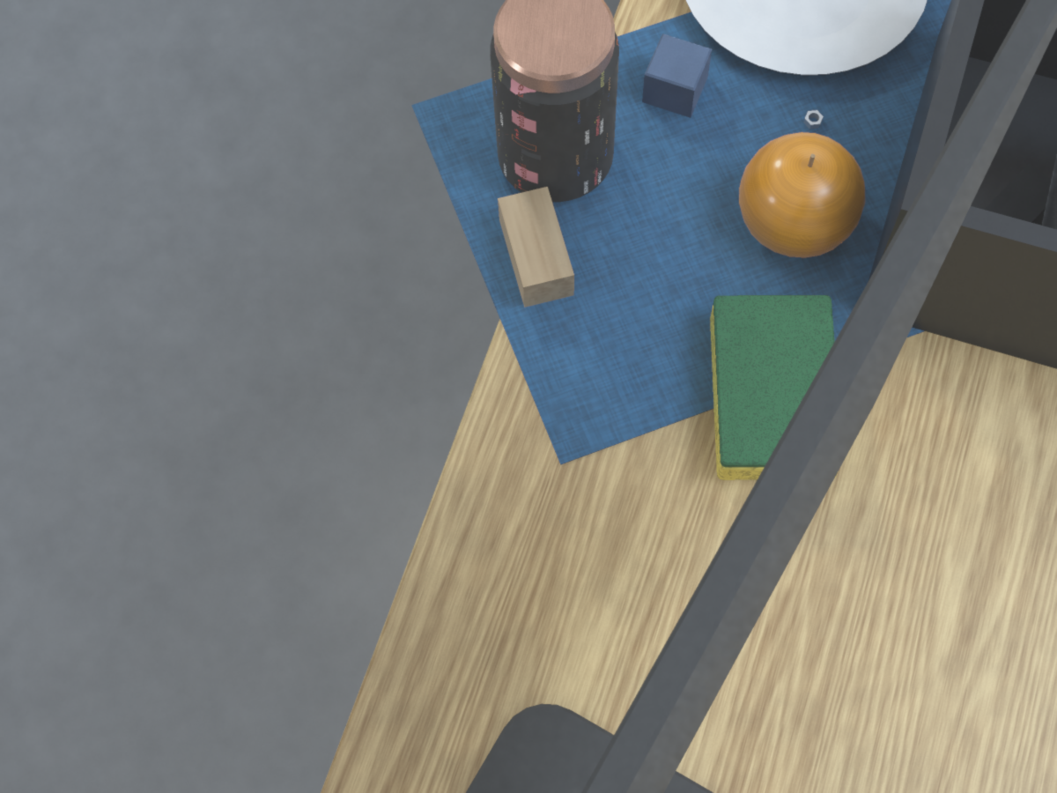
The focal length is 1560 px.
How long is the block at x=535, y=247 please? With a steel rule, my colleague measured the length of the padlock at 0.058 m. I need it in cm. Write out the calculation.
Depth ~ 89.5 cm
Opposite edges: (521, 193), (551, 300)
Size in pixels = sqrt((551 - 521)**2 + (300 - 193)**2) = 111 px
Physical size = depth * size in pixels / focal length = 89.5 * 111 / 1560 = 6.4 cm
